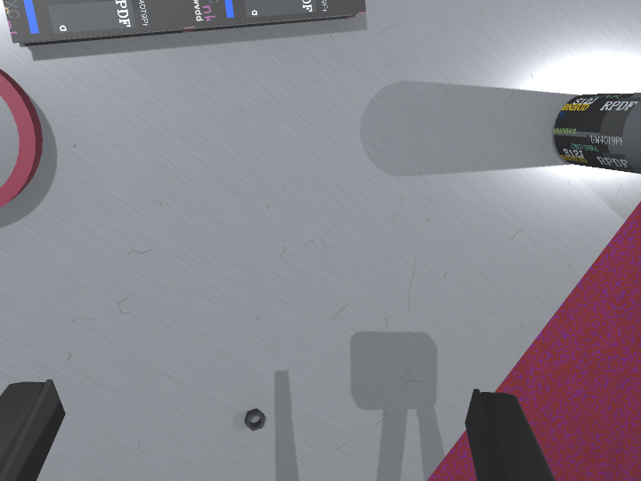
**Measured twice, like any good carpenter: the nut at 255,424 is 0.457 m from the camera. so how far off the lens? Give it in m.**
0.457 m.

